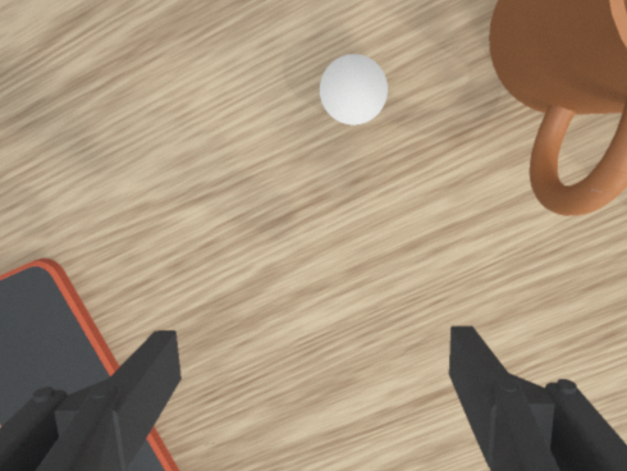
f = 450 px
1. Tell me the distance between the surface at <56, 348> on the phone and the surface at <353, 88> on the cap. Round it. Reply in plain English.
It comes to 7 inches.
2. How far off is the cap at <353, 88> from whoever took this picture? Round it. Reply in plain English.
Somewhere near 7 inches.
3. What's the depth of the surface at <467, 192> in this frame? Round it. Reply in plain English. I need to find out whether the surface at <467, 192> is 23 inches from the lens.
It's about 8 inches away.
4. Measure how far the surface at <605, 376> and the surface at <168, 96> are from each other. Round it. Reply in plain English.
roughly 10 inches
